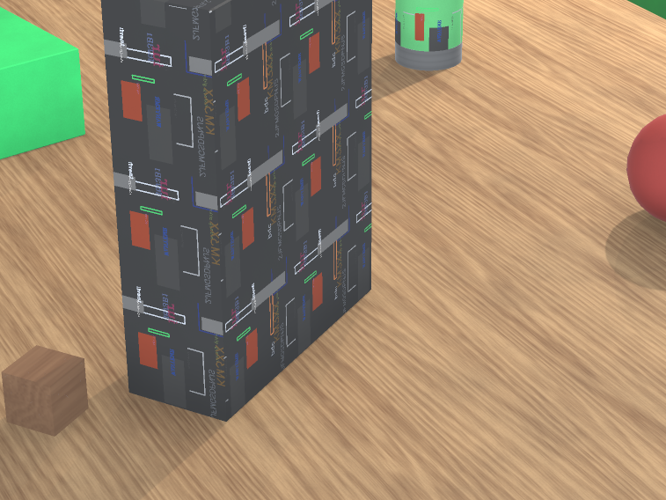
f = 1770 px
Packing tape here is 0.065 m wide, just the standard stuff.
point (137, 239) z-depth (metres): 0.856
